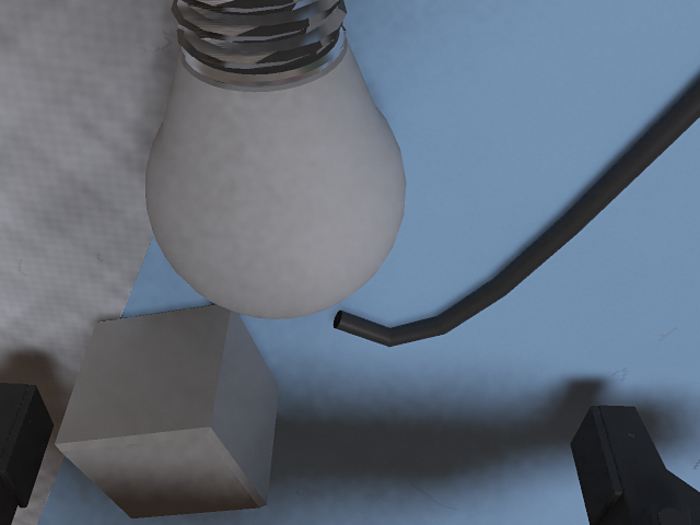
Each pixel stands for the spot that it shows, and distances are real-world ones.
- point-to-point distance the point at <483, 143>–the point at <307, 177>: 38 mm
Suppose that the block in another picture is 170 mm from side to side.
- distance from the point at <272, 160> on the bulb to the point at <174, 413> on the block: 56 mm
